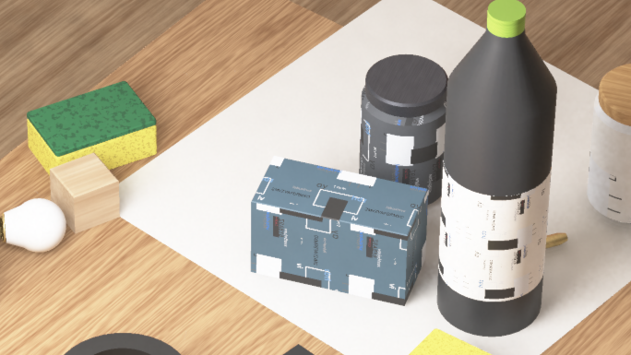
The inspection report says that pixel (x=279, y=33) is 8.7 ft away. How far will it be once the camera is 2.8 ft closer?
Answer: 5.9 ft
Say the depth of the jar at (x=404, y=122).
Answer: About 8 ft
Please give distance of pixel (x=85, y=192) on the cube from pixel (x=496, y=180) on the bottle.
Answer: About 1 ft
